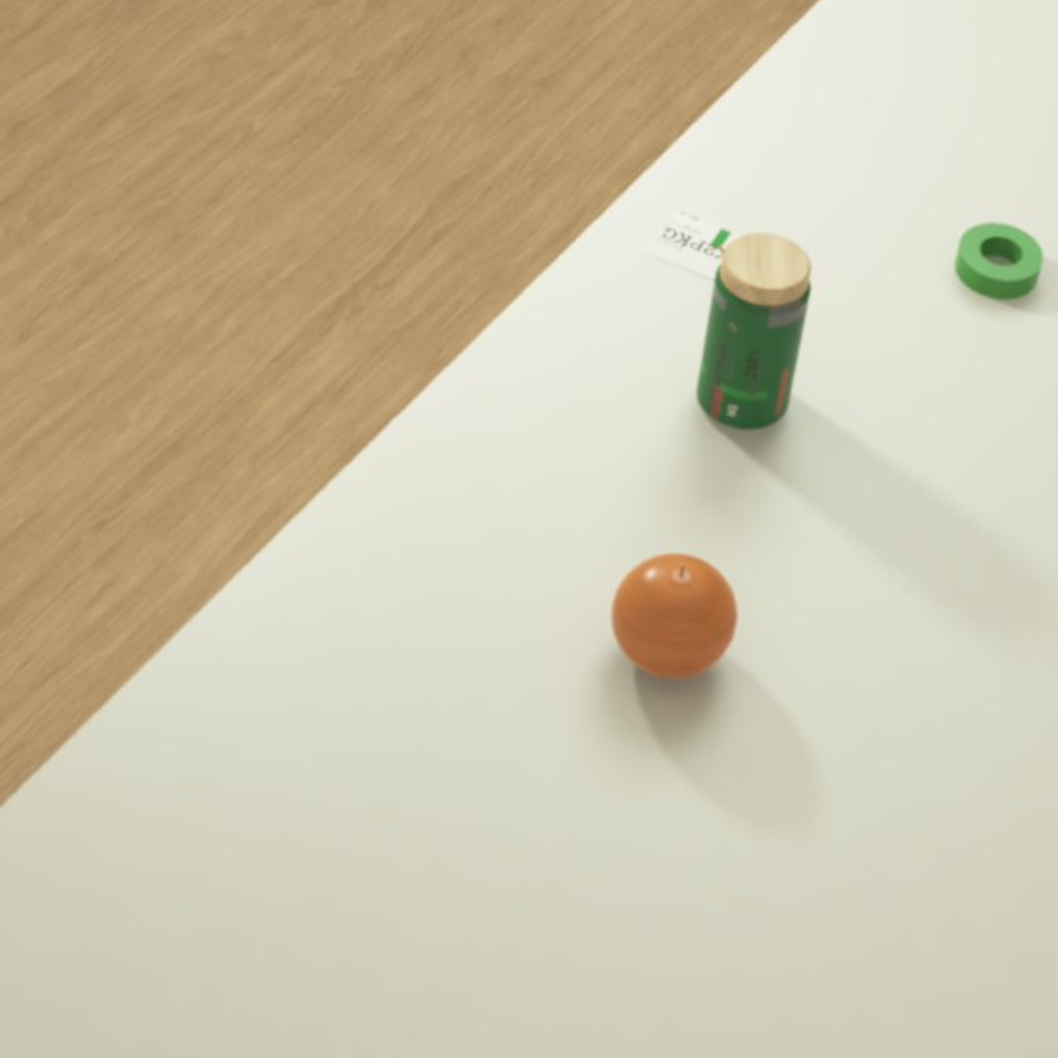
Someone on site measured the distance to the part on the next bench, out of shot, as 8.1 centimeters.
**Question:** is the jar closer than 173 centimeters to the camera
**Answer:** nope

